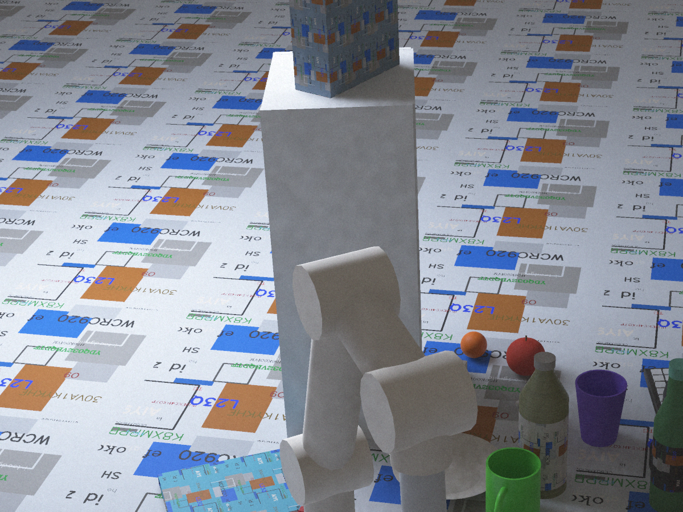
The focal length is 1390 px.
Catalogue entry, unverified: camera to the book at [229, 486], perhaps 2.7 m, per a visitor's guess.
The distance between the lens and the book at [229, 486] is 2 m.
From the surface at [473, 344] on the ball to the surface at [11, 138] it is 1.5 m.
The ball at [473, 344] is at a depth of 2.3 m.
